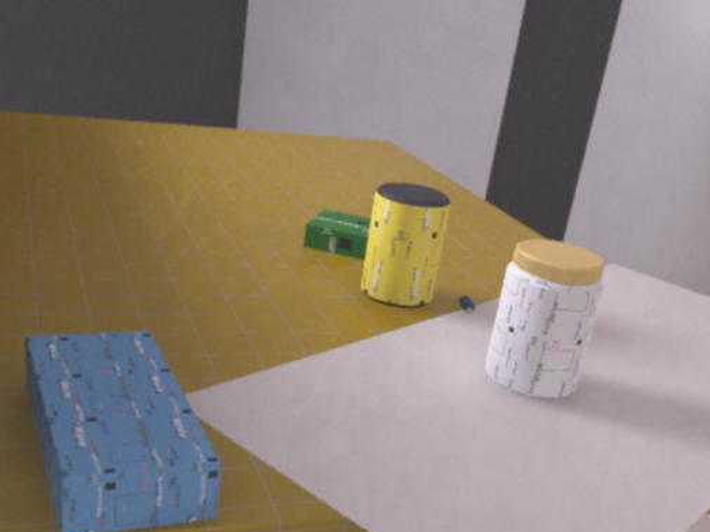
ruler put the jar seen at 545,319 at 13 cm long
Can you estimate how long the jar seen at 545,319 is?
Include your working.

Actual size ~ 13.0 cm (given)
There's nothing to calculate: the length is 13.0 cm.
